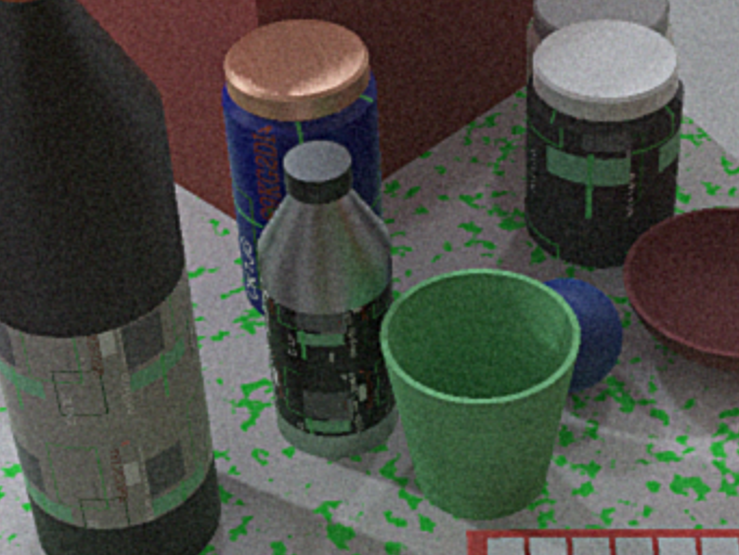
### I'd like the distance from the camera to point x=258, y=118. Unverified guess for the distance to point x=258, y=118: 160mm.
approx. 869mm

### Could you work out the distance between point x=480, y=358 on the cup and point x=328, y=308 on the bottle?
approx. 92mm

